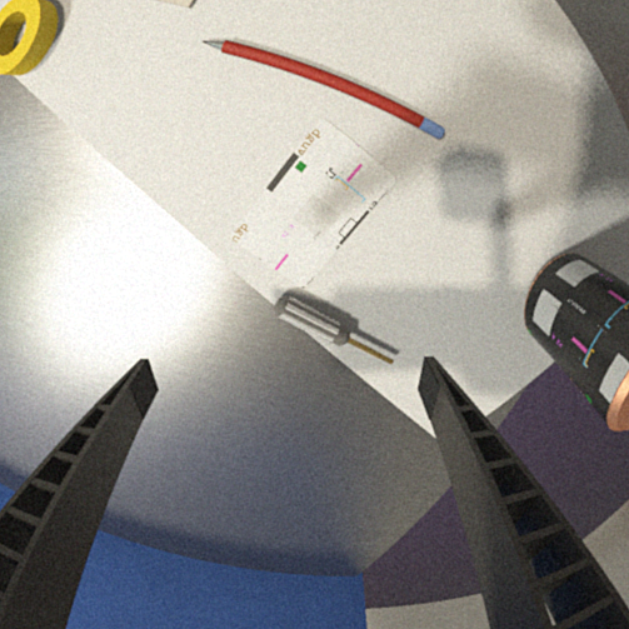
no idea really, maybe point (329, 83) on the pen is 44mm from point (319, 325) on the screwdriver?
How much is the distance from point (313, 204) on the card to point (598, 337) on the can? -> 176mm
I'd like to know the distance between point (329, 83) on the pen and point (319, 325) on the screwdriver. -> 137mm
